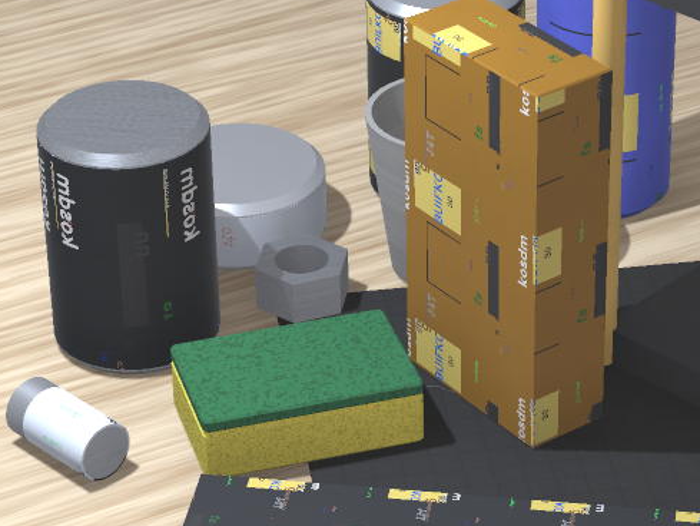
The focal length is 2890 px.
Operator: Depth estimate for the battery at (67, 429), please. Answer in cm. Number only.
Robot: 119
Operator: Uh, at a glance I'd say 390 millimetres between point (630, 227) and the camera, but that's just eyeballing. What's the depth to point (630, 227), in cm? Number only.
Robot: 136.2
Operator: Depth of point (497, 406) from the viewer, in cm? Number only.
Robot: 121.8
